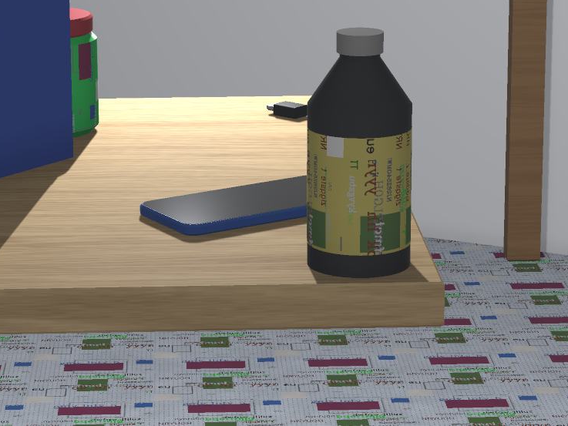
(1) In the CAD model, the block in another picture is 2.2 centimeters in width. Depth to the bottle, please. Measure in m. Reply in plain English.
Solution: Looks like 1.31 m.
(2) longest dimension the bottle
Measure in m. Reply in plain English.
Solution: I'd say 0.16 m.
